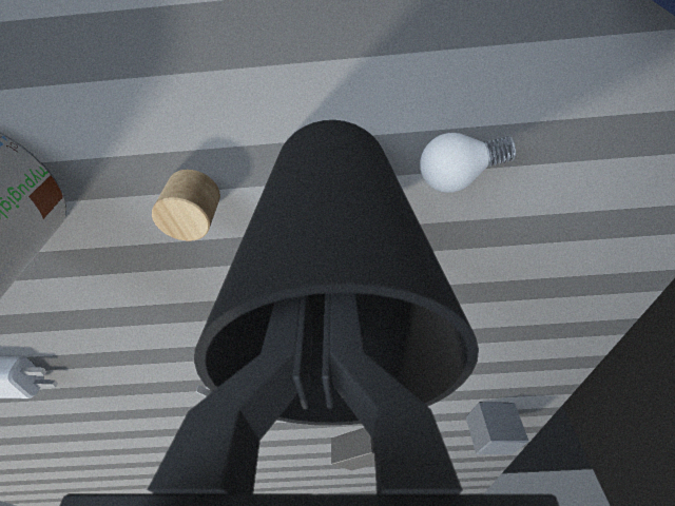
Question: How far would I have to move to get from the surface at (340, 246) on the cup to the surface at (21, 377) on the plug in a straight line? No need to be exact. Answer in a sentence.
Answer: The straight-line distance between the surface at (340, 246) on the cup and the surface at (21, 377) on the plug is 35 cm.

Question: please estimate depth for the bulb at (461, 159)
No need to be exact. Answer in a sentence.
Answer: Seen from the camera, the bulb at (461, 159) lies at a depth of 16 cm.

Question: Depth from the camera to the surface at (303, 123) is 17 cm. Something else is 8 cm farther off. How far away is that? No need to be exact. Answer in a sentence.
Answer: Going by the figure you gave, it's 25 cm.

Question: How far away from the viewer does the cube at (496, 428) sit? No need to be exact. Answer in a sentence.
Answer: The range from the camera to the cube at (496, 428) is 38 cm.

